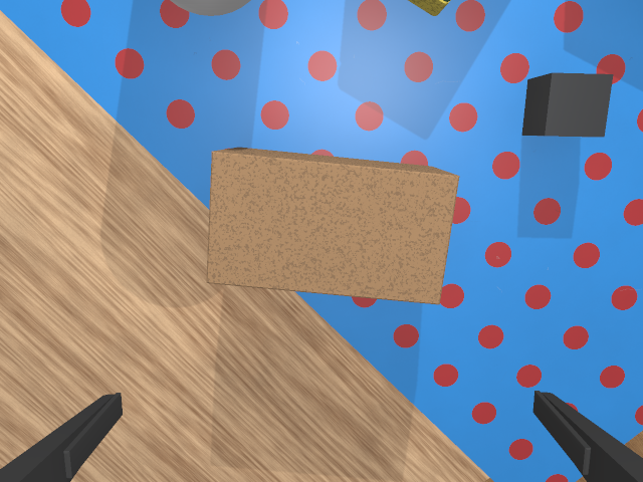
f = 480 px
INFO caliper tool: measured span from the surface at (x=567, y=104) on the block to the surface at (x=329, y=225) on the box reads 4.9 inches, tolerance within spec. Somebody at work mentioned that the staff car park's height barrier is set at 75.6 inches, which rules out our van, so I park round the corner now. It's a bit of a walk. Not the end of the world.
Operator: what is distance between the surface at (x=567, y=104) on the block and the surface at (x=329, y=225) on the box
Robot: It's 4.9 inches.
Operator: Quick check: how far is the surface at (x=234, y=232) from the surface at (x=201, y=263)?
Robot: I get 2.9 inches.
